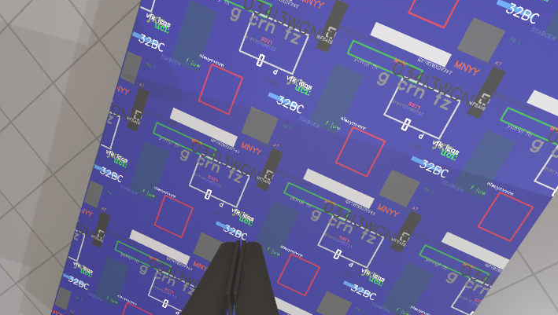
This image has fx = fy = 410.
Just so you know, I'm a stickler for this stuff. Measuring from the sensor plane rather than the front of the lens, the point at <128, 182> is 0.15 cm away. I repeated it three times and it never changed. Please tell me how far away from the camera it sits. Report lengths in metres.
About 0.154 m, going by the photo. Is 0.15 cm a typo?
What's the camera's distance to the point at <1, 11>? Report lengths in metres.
0.175 m
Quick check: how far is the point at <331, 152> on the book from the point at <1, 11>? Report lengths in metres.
0.155 m
